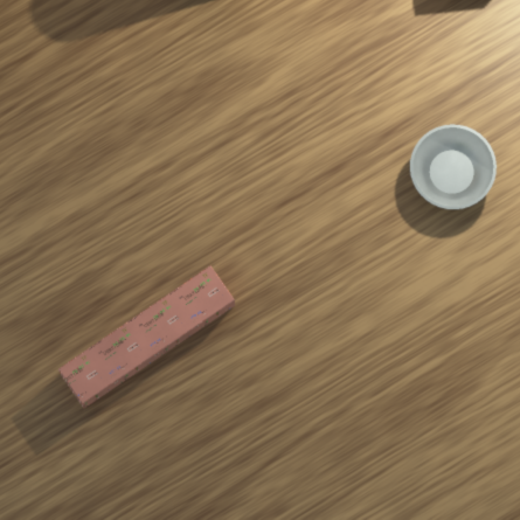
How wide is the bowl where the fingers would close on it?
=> The span of the bowl from edge to edge is 0.3 feet.
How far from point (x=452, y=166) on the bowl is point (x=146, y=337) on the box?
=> Taking depth into account, point (x=146, y=337) on the box and point (x=452, y=166) on the bowl are 1.2 feet apart.
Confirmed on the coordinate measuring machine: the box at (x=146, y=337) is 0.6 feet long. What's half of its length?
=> Going by the figure you gave, it's 0.3 feet.
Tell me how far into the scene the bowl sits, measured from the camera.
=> The distance between the lens and the bowl is 11.6 feet.
